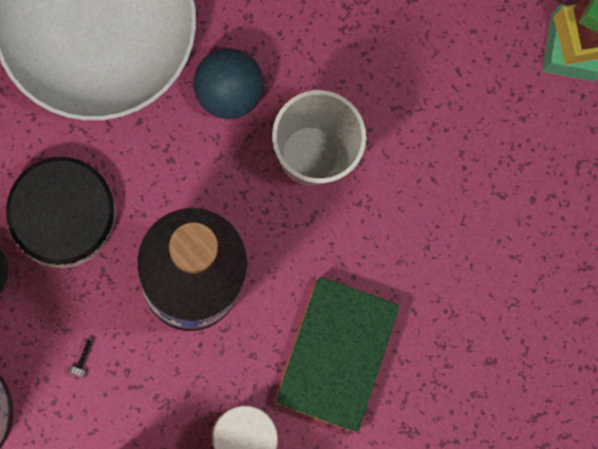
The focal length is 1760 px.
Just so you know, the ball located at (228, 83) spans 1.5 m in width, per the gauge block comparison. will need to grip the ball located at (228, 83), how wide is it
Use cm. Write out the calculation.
1.5 m can't be right, so I'll go by the picture.
Distance ≈ 138.0 cm
Opposite edges: (193, 83), (263, 83)
Size in pixels = 263 - 193 = 70 px
Real size = distance · size in pixels / focal length = 138.0 · 70 / 1760 = 5.5 cm
